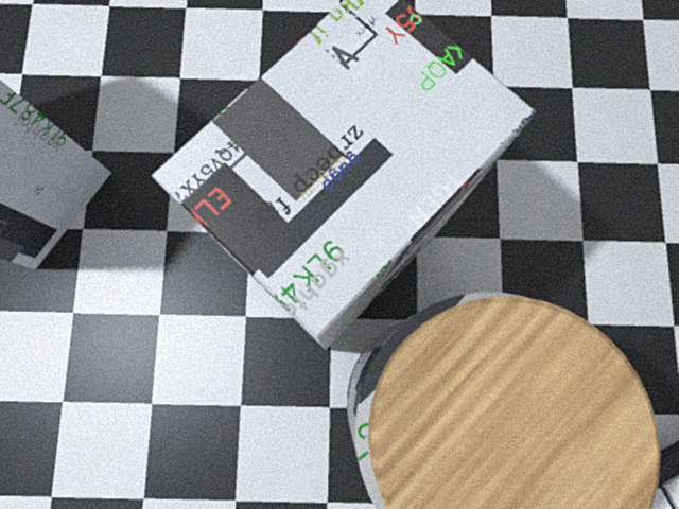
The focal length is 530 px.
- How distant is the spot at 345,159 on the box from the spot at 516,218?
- 18.9 centimeters.
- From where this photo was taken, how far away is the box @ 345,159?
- 15.2 centimeters.
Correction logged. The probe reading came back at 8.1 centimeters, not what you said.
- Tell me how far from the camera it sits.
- 8.1 centimeters.
